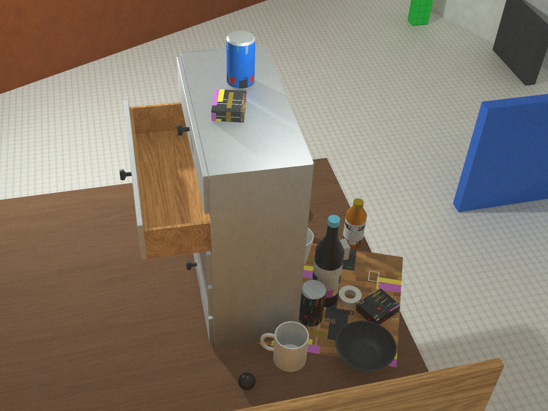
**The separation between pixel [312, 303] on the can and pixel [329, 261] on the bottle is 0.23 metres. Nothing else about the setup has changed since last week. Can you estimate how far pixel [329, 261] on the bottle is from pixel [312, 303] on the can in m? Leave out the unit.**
0.23

